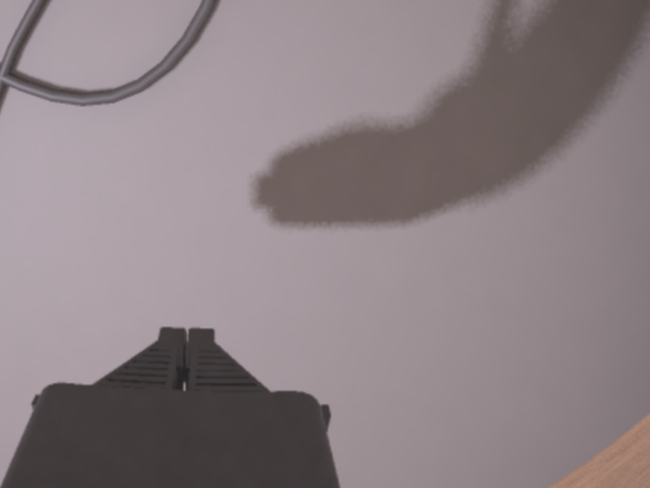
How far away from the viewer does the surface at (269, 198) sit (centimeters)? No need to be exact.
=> 26 centimetres
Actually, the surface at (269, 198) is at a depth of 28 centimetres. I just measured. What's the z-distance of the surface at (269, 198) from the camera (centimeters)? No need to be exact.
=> 28 centimetres
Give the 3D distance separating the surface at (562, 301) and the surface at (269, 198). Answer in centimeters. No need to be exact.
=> 28 centimetres
